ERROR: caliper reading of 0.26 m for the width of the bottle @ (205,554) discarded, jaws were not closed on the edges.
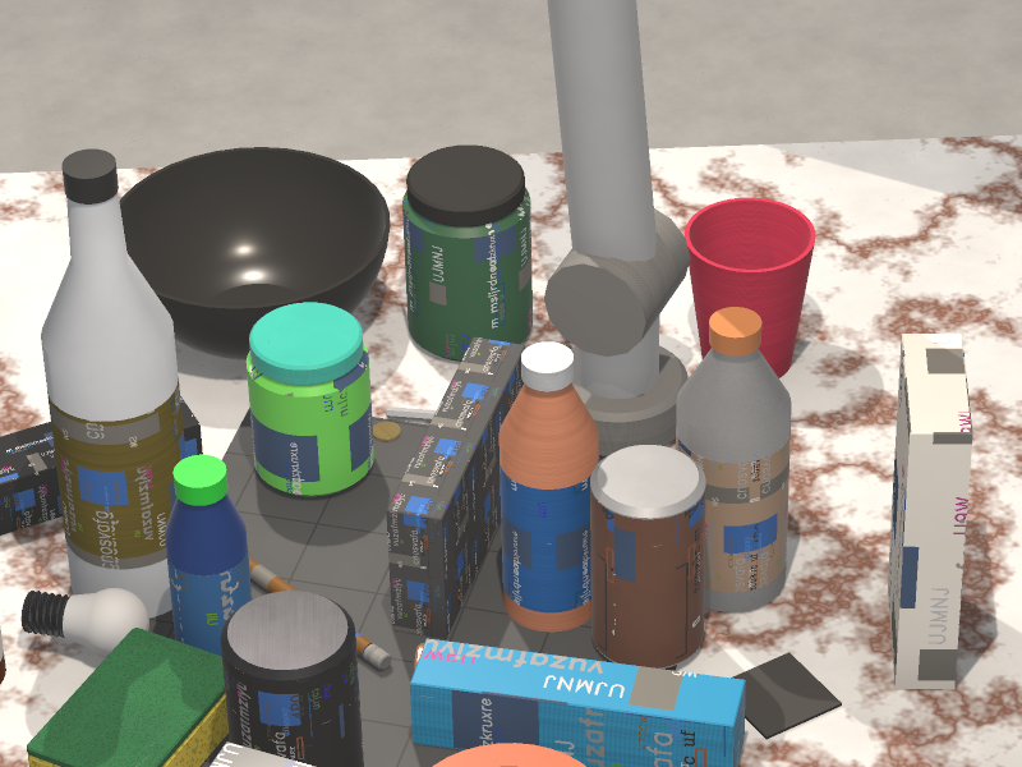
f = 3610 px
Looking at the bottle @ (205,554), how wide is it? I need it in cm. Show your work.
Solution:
Distance from the camera ≈ 205.5 cm
Opposite edges: (168, 559), (247, 551)
Size in pixels = √((247 - 168)² + (559 - 551)²) = 79 px
Physical size = distance from the camera × size in pixels / focal length = 205.5 × 79 / 3610 = 4.5 cm
